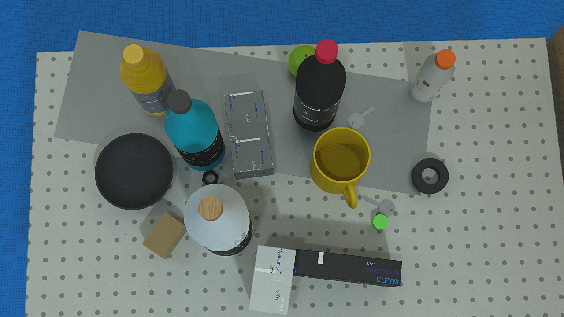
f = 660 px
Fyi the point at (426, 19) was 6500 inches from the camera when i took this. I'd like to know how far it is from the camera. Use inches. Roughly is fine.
That 6500 inches doesn't fit this picture. I'd estimate 82 inches.
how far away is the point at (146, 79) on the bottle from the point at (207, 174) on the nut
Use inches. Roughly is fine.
8 inches
